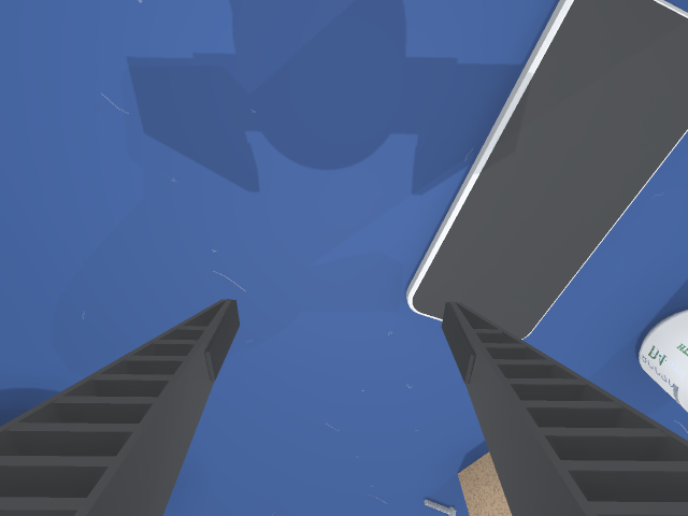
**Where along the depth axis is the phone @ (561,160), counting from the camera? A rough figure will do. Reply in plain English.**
I'd say 0.15 m.

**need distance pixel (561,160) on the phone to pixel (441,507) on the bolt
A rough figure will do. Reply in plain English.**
They're about 0.27 m apart.

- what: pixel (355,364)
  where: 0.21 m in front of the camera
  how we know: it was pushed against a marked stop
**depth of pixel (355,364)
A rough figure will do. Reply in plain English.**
The depth is 0.21 m.

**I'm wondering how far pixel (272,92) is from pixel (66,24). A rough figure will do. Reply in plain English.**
It comes to 0.08 m.

